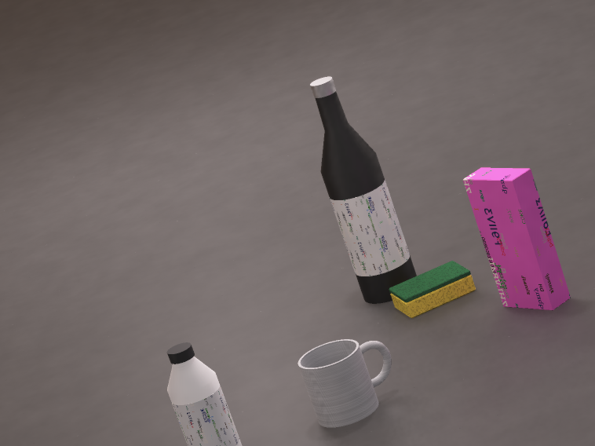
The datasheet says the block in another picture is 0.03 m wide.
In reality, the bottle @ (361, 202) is 0.07 m wide.
